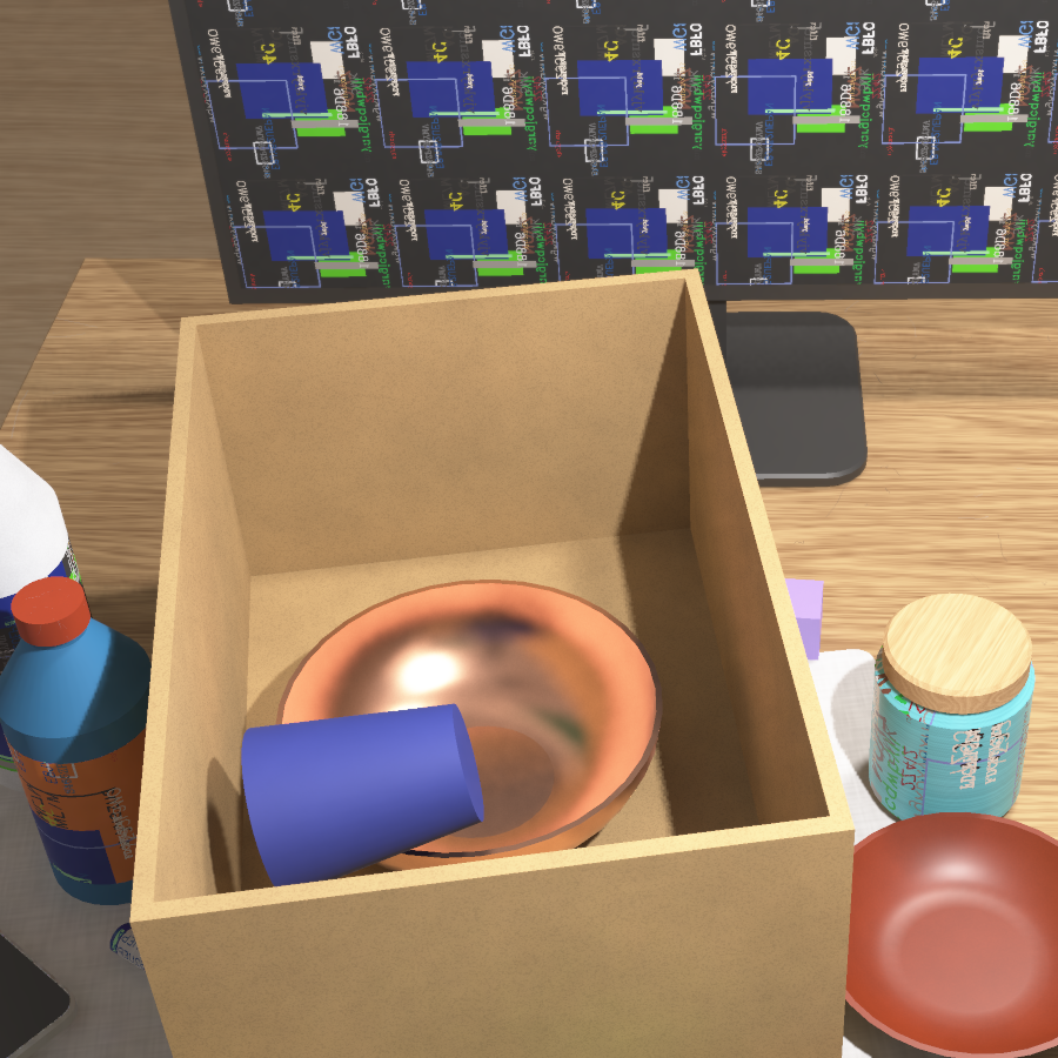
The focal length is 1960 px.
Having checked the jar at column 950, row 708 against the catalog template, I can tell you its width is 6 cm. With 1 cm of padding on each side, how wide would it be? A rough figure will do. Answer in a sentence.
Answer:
It works out to 8 cm.
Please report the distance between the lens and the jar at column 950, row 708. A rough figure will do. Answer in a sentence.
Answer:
Measured from the camera, the jar at column 950, row 708 is 73 cm away.
